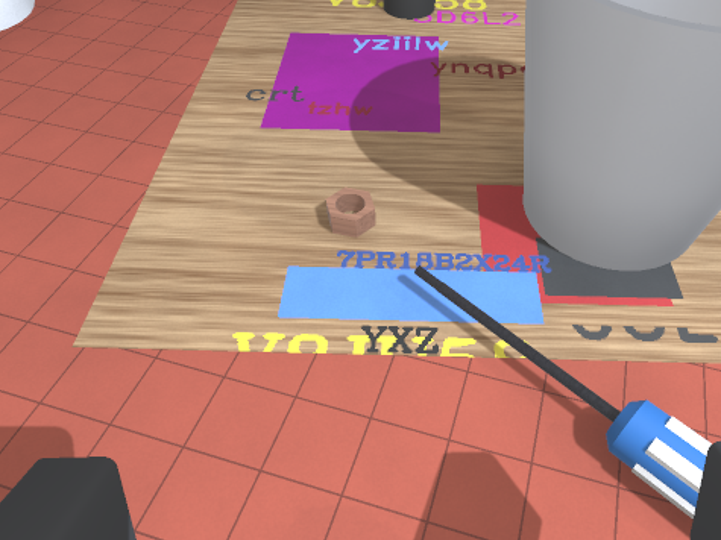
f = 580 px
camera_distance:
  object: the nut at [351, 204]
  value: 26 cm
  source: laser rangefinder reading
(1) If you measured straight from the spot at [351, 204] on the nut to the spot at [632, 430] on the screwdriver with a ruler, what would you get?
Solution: About 14.8 cm.
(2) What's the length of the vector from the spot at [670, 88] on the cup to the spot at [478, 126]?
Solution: About 14.7 cm.
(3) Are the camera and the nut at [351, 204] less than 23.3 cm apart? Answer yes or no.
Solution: No.
